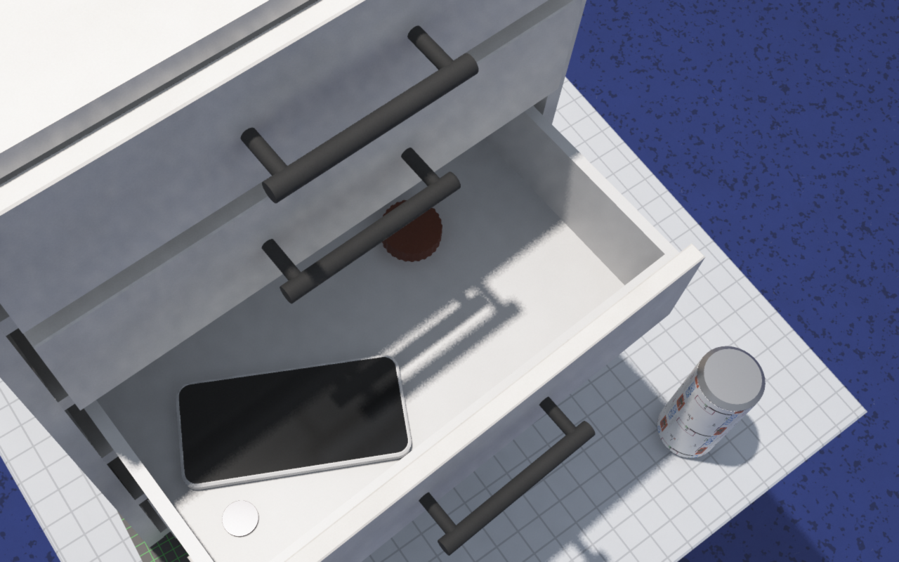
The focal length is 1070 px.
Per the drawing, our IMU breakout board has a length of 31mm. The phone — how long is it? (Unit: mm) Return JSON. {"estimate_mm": 141}
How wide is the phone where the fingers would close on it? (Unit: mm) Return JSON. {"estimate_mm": 68}
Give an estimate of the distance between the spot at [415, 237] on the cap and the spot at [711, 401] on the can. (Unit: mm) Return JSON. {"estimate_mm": 265}
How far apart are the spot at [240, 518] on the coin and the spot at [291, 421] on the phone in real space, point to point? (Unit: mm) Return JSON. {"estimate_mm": 66}
